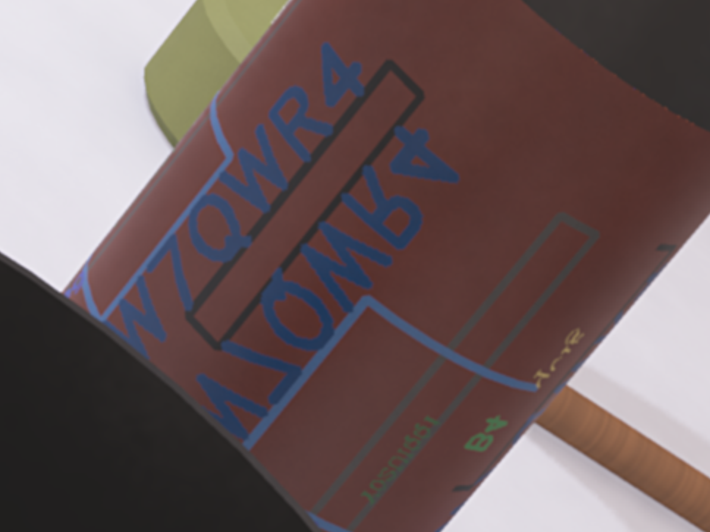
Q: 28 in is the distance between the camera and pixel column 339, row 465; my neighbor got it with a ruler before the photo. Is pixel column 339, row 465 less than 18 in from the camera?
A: nope
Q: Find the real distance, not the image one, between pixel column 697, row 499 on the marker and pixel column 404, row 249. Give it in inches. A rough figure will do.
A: 14 in
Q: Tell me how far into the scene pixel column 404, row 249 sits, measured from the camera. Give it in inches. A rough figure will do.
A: 27 in
